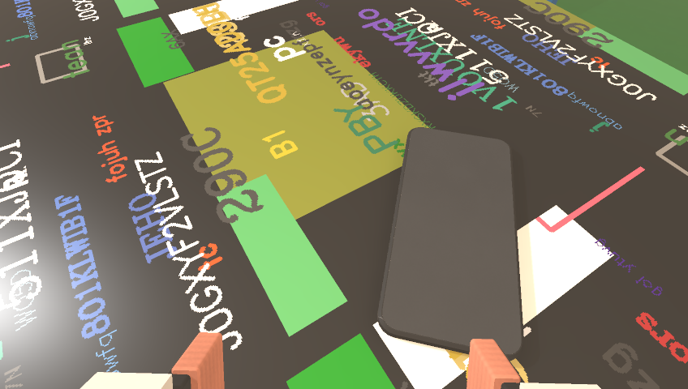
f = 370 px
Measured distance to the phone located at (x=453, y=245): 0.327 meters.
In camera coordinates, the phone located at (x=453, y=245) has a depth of 0.327 meters.
